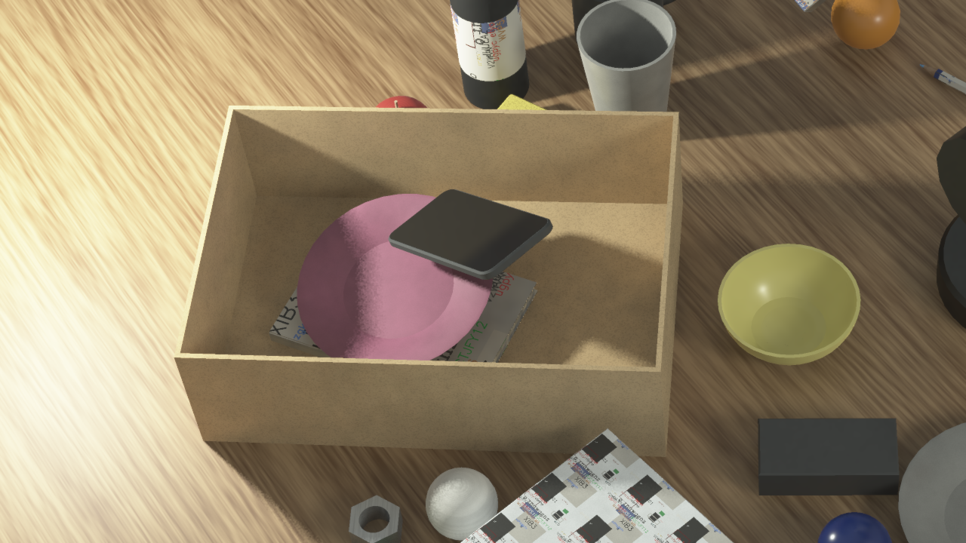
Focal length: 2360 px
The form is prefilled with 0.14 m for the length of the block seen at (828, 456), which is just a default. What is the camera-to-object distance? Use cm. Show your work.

Real size ≈ 10.7 cm
Endpoints: (758, 456), (897, 456)
Size in pixels = 897 - 758 = 139 px
Distance = focal length · real size / size in pixels = 2360 · 10.7 / 139 = 181.7 cm
